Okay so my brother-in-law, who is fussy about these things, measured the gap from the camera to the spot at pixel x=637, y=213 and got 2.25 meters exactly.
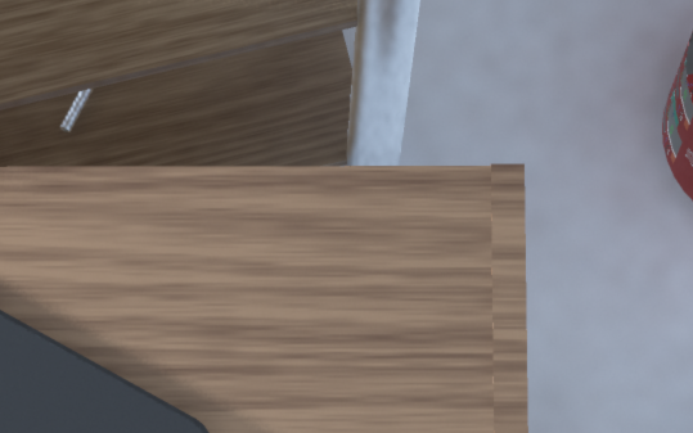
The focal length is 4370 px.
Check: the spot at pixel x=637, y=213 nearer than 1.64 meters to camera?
Nope.
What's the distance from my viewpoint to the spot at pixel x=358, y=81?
Approx. 2.06 meters.
